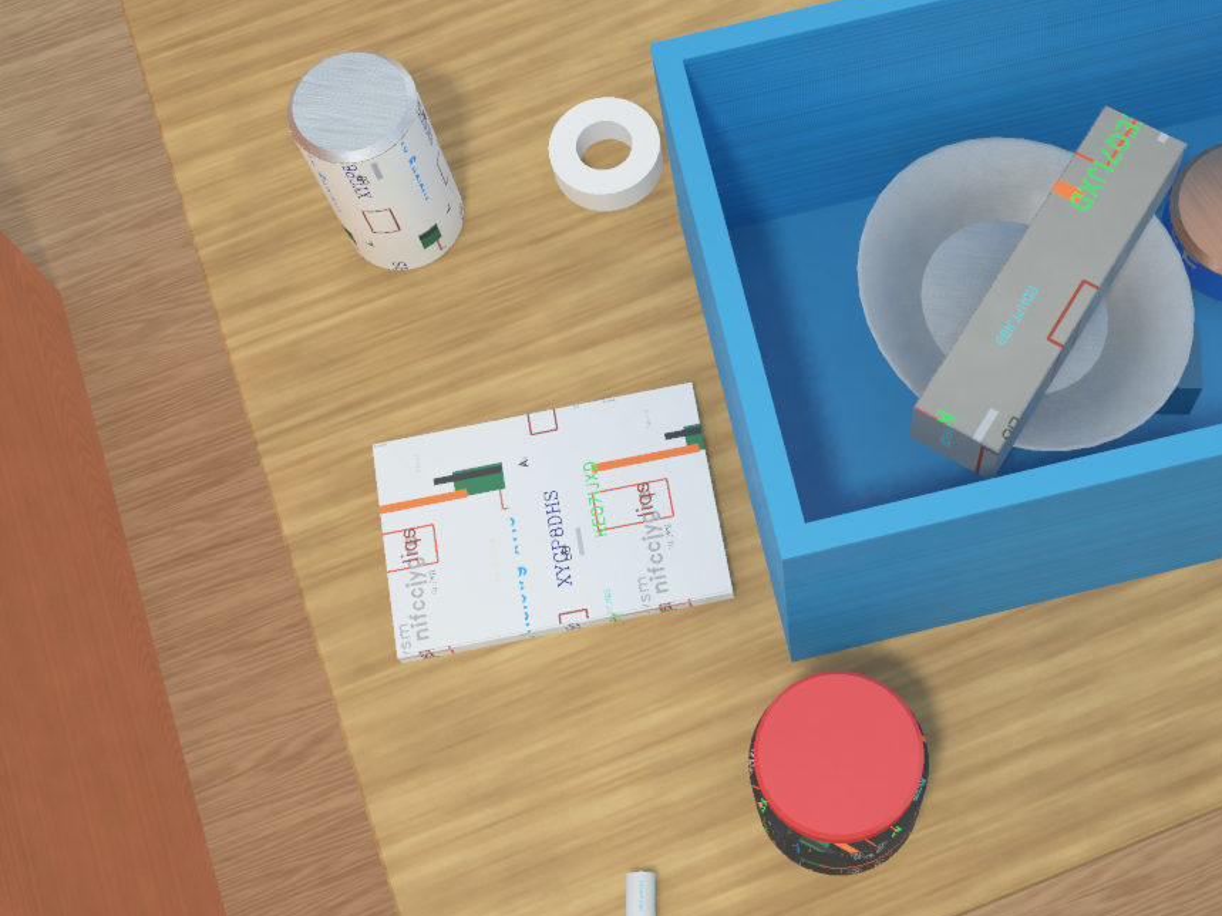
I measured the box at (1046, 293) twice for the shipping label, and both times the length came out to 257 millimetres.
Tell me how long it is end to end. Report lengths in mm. 257 millimetres
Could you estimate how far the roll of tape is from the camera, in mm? About 1270 millimetres
